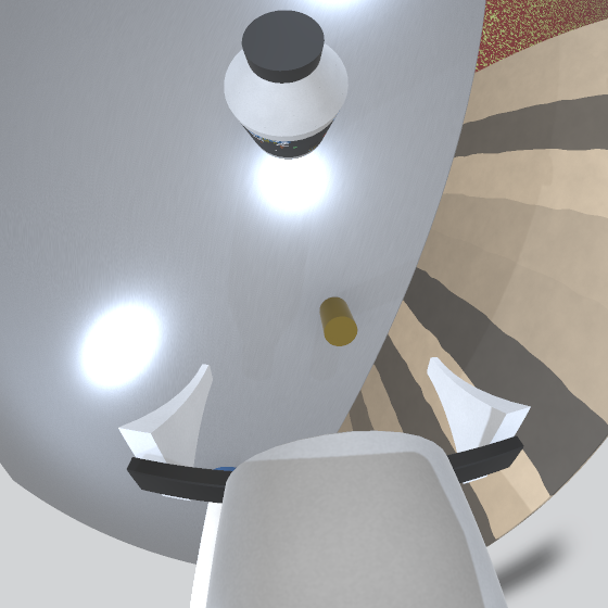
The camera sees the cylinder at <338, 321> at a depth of 22.9 cm.
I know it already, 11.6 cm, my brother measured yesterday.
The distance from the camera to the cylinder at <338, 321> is 11.6 cm.
